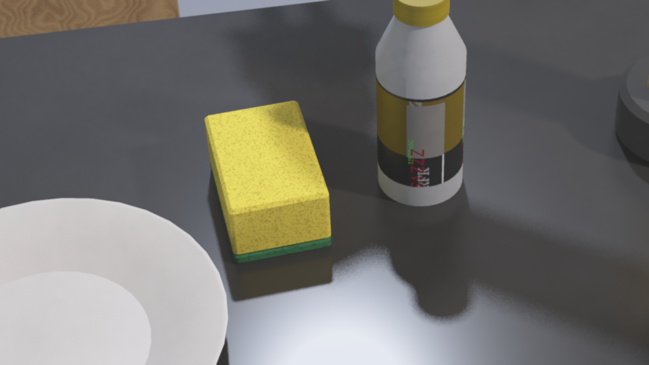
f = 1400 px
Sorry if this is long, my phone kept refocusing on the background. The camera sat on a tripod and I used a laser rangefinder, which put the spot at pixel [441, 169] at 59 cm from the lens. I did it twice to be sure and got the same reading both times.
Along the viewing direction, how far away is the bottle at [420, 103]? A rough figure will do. The bottle at [420, 103] has a depth from the camera of 56 cm.
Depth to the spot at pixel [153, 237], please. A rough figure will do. Seen from the camera, the spot at pixel [153, 237] lies at a depth of 58 cm.
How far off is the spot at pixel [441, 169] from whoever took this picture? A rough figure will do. The spot at pixel [441, 169] sits 59 cm from the camera.
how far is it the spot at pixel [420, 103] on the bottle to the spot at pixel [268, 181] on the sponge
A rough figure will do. In the real scene, the spot at pixel [420, 103] on the bottle and the spot at pixel [268, 181] on the sponge are separated by 7 cm, point to point.
